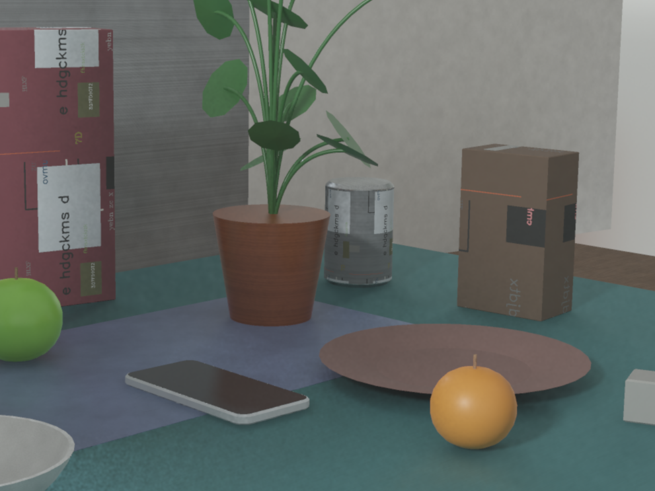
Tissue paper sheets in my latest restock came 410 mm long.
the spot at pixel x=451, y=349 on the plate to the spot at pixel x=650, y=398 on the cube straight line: 235 mm
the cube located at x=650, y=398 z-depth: 1052 mm
